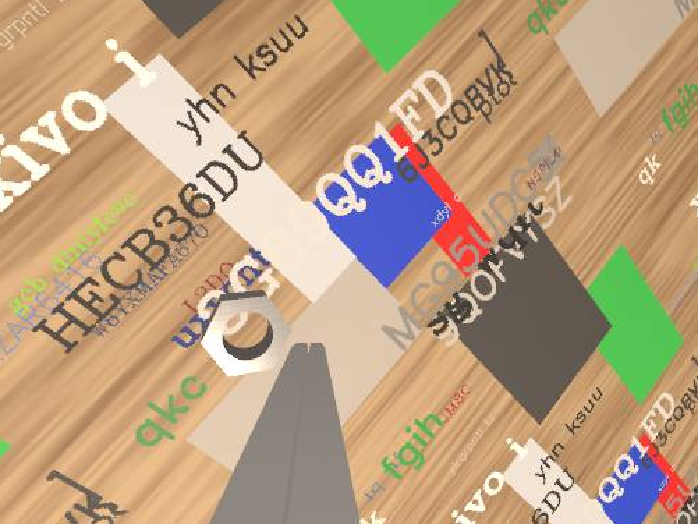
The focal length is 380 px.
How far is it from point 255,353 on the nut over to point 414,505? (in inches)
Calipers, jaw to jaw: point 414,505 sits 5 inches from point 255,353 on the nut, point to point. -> 5 inches
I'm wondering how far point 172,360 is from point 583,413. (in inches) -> 9.5 inches
